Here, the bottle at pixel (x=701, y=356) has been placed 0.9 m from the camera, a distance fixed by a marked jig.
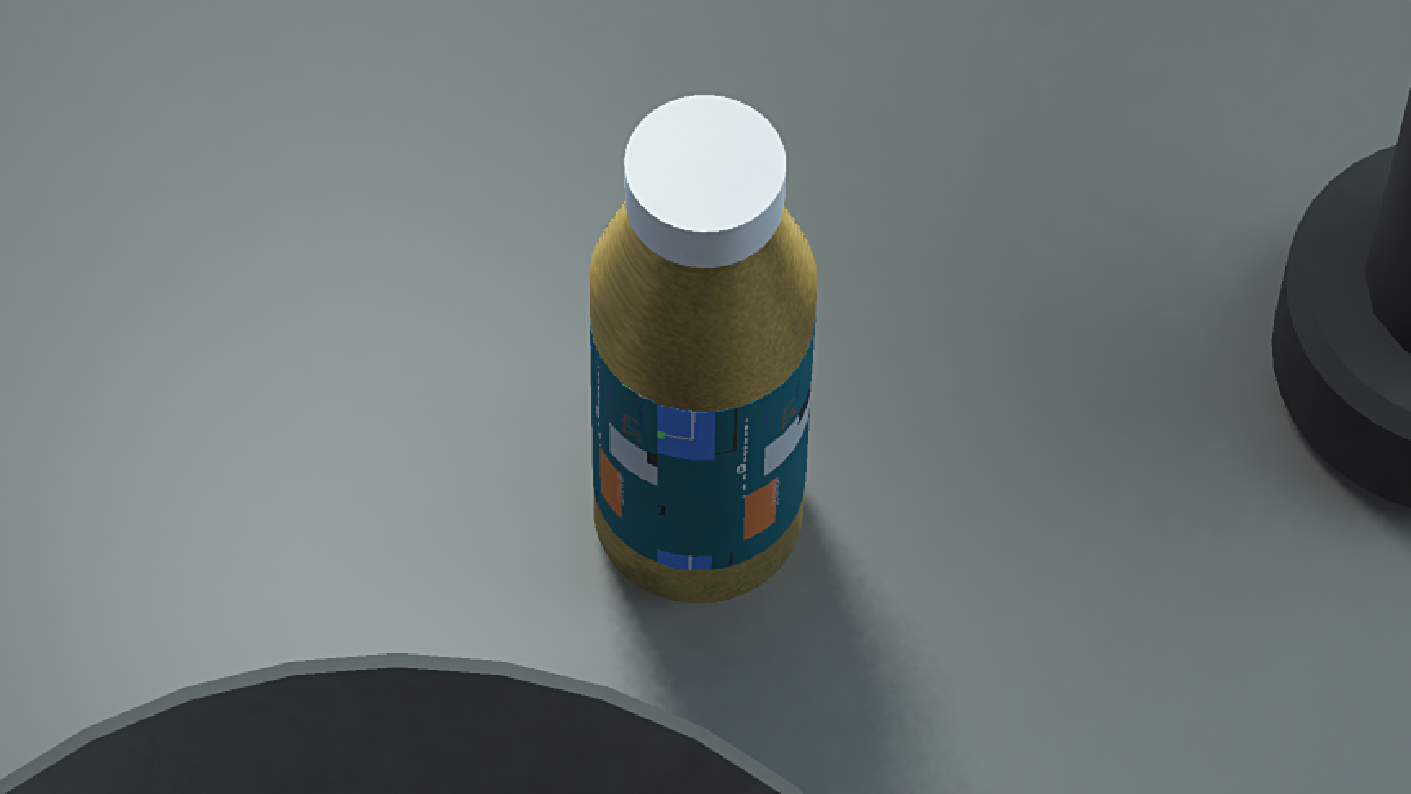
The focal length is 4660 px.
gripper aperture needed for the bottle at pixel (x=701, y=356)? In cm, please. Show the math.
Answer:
Depth = 90.0 cm (as stated)
Edge pixels: (590, 348), (812, 348)
Span in pixels = 812 - 590 = 222 px
Real span = depth * span in pixels / focal length = 90.0 * 222 / 4660 = 4.3 cm
